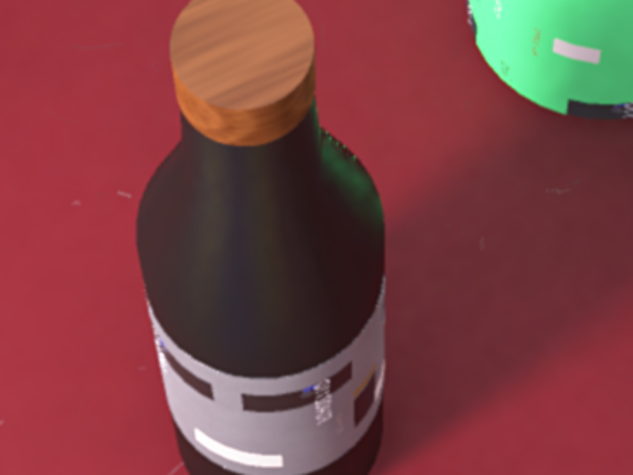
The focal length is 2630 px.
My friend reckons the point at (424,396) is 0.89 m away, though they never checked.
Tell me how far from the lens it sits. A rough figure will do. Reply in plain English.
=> The depth is 0.76 m.
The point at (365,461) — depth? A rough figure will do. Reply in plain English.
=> It's about 0.74 m away.
